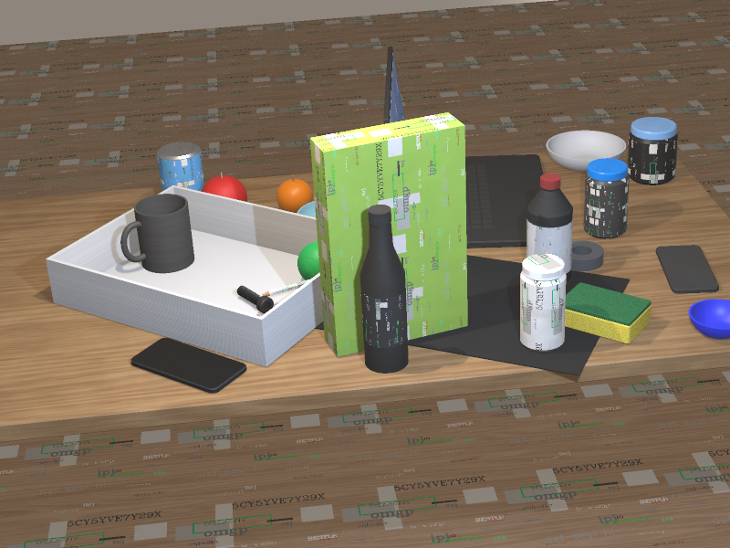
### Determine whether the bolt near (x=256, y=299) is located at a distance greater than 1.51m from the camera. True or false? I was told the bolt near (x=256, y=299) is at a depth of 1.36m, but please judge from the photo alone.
True.

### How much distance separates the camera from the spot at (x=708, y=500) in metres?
It's roughly 2.97m from the lens.

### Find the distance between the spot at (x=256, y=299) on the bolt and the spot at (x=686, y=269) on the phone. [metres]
Straight line: 0.65m.

